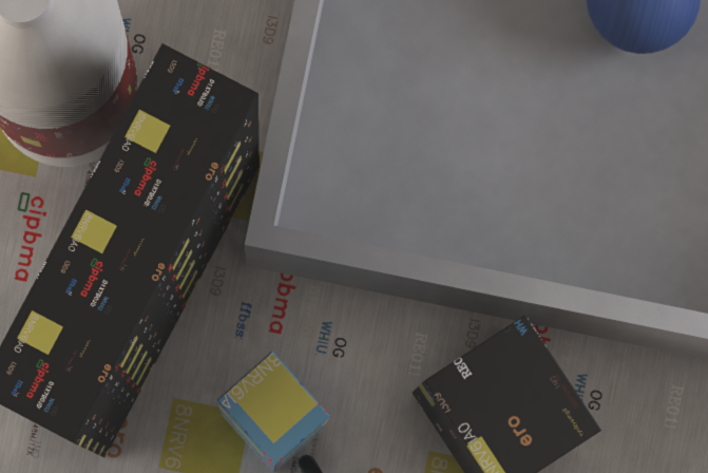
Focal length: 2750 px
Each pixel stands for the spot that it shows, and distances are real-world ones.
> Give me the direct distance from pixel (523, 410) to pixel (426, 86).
Approx. 0.8 ft.
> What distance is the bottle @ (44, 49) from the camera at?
Approx. 4.5 ft.
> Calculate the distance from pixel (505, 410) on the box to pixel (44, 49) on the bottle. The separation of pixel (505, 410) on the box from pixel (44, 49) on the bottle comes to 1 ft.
1 ft.
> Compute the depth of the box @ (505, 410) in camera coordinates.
Approx. 4.6 ft.
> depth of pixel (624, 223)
Approx. 5 ft.
